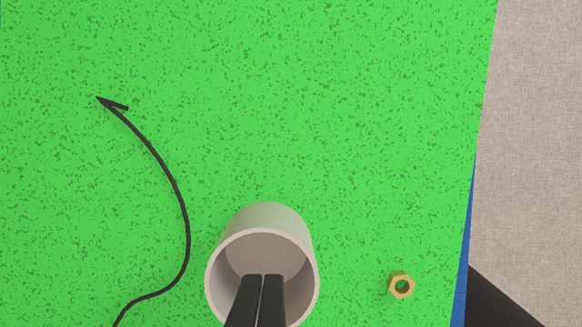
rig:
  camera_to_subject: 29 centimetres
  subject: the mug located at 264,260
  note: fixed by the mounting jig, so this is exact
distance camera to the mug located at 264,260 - 29 centimetres
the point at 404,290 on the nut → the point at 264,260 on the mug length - 10.4 centimetres
